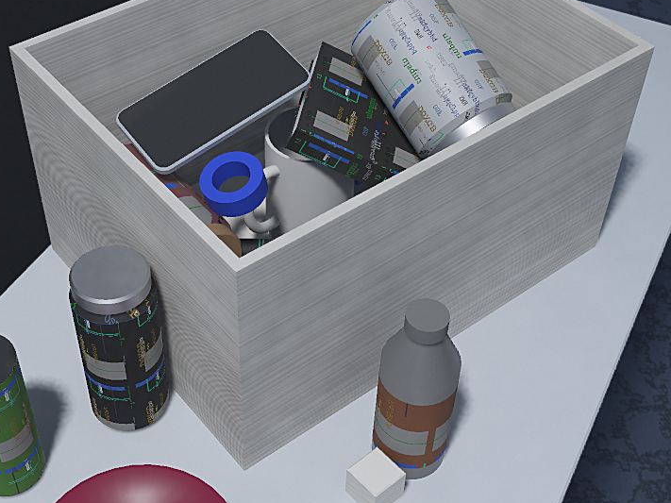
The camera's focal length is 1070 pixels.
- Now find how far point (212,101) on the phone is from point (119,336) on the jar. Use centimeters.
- approximately 23.6 cm
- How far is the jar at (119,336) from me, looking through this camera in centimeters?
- approximately 75.5 cm
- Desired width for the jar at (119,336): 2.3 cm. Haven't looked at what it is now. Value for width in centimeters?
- approximately 5.9 cm
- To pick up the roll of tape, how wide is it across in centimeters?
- approximately 5 cm
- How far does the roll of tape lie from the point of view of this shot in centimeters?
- approximately 84.6 cm
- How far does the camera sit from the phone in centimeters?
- approximately 89.1 cm
